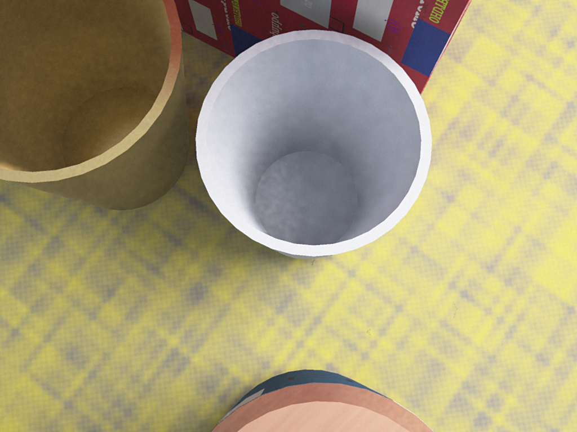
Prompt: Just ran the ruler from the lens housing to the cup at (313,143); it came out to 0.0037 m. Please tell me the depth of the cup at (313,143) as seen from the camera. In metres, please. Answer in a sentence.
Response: Roughly 0.274 m. The 0.0037 m figure must have the wrong number or unit.

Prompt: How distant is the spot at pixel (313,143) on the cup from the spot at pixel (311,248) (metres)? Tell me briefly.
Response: Straight line: 0.092 m.

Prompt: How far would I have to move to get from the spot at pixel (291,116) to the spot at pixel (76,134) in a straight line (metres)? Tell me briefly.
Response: Straight line: 0.095 m.

